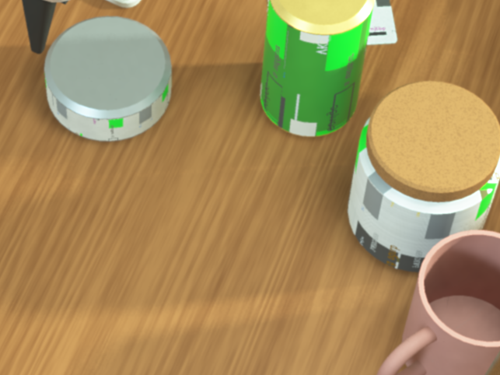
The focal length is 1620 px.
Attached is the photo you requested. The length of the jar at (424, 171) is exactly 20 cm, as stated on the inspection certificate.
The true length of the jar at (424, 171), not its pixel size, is 20 cm.
